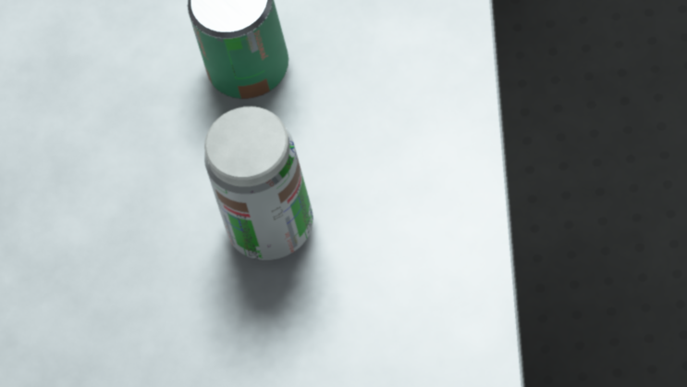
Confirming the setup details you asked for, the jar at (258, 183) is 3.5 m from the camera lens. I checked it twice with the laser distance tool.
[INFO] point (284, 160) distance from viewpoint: 3.5 m
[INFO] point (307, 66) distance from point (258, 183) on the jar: 0.3 m
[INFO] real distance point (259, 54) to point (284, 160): 0.2 m
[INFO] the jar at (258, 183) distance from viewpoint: 3.5 m
